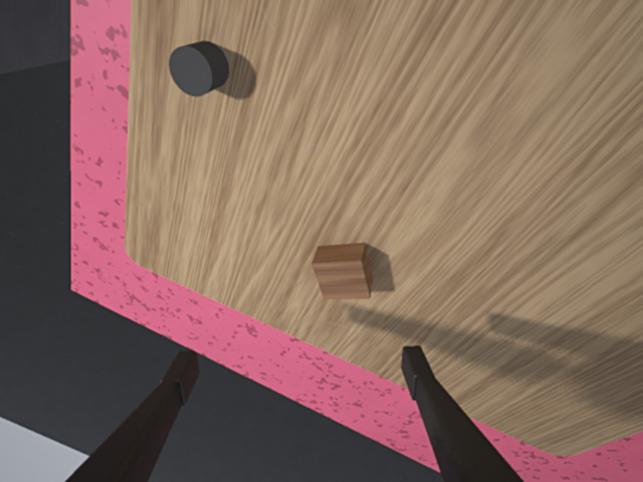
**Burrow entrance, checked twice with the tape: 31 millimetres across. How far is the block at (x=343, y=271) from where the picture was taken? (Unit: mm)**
Roughly 211 millimetres.

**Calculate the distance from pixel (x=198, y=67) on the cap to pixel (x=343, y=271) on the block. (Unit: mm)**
Just about 133 millimetres.

